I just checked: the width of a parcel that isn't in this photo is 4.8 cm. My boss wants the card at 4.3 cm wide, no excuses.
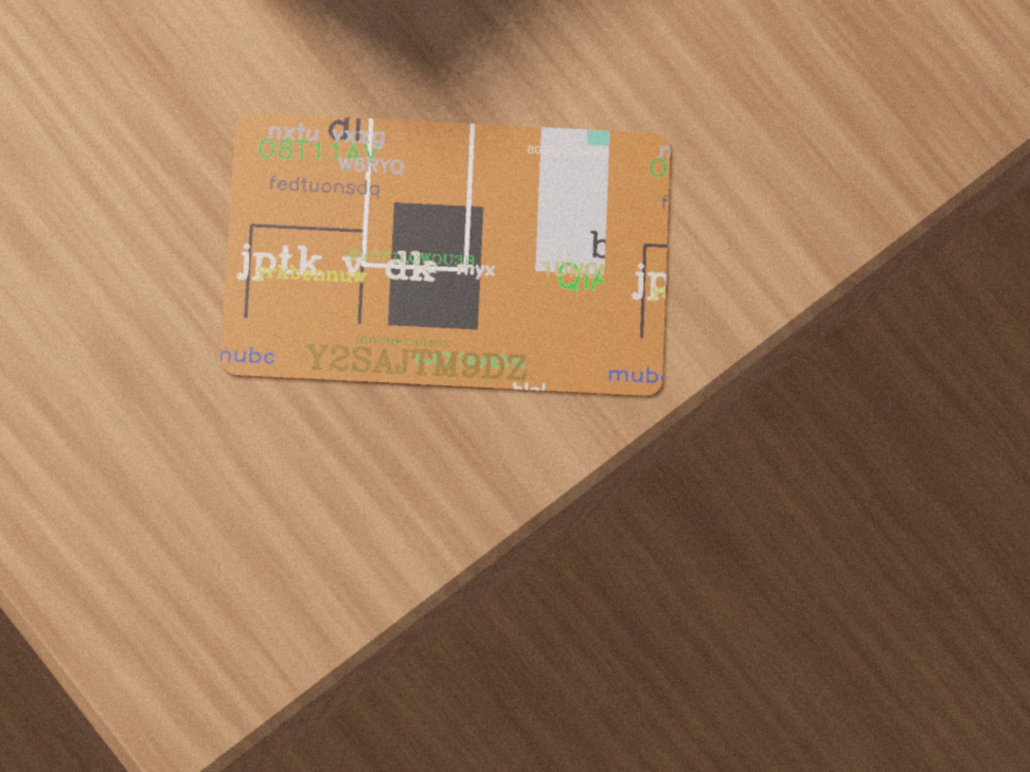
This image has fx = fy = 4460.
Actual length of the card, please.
8.6 cm
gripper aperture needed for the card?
5.4 cm
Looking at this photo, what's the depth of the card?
87.3 cm
